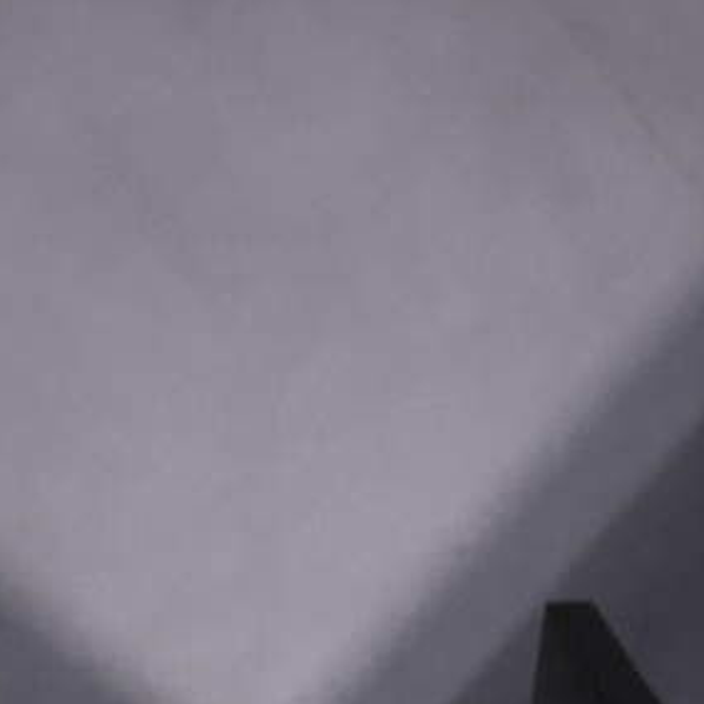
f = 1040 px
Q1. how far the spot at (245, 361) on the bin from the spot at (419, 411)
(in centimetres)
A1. roughly 5.6 centimeters

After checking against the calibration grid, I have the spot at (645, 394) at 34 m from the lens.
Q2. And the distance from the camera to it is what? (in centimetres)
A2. I think there's been a mix-up: it looks like 33.5 centimeters, not 34 m.

